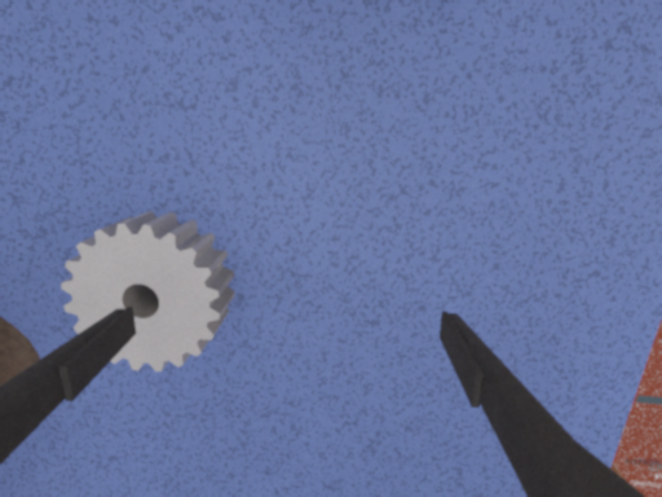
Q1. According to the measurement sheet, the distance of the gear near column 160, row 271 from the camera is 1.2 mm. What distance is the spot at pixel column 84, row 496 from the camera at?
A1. The spot at pixel column 84, row 496 sits about 209 mm away.

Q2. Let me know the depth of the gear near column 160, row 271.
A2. It looks closer to 151 mm, so I'd double-check that 1.2 mm.

